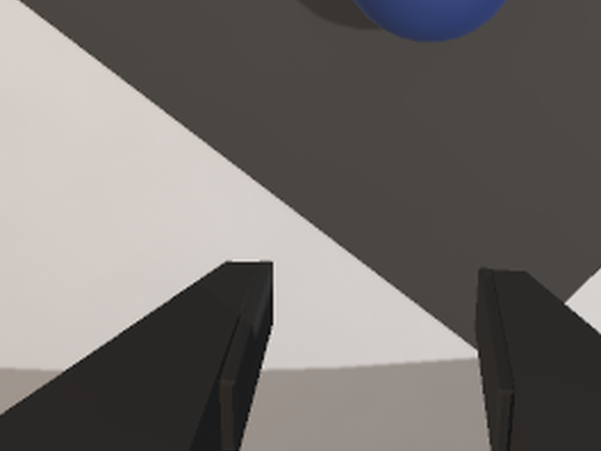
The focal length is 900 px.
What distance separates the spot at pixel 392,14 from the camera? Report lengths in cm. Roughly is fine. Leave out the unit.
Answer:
31
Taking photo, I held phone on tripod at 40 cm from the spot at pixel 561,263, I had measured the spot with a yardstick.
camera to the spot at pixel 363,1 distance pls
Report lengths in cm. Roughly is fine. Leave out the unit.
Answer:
31
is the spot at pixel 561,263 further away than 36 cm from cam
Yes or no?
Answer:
yes
